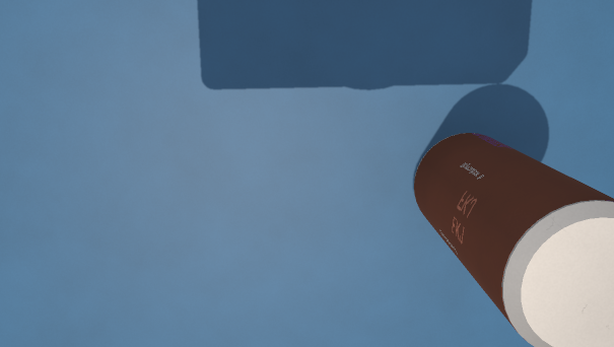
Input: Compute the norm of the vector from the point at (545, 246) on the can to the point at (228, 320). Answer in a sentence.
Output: That's roughly 194 millimetres.
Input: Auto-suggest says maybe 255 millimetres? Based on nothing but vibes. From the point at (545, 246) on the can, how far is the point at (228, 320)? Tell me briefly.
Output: Roughly 194 millimetres.
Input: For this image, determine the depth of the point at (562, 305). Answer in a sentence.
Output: I'd say 187 millimetres.
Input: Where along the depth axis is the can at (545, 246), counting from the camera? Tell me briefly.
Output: Somewhere near 183 millimetres.
